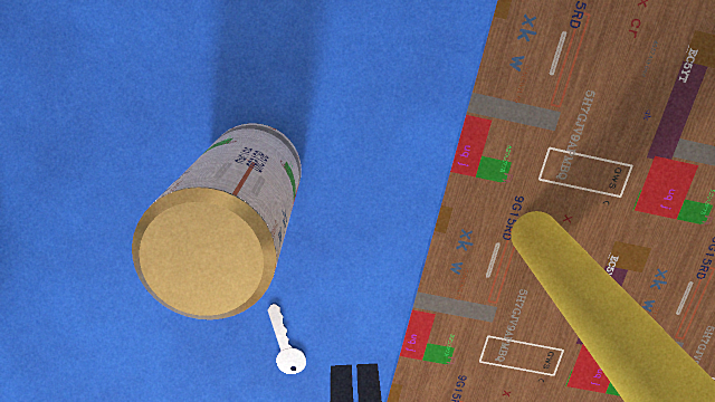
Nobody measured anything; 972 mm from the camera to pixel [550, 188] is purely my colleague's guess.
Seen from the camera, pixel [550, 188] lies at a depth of 1090 mm.
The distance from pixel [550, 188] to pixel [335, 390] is 1052 mm.
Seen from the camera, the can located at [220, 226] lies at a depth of 209 mm.
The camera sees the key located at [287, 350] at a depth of 374 mm.
